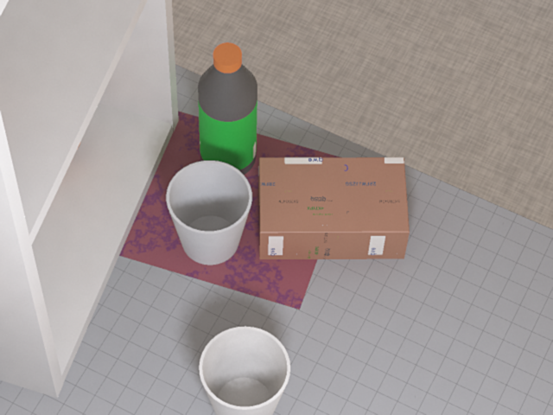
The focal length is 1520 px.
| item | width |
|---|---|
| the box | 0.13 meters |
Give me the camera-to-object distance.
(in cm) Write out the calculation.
True size ≈ 13.0 cm (given)
Endpoints: (333, 157), (333, 258)
Size in the image = 258 - 157 = 101 px
Depth = focal length × true size / size in the image = 1520 × 13.0 / 101 = 195.6 cm
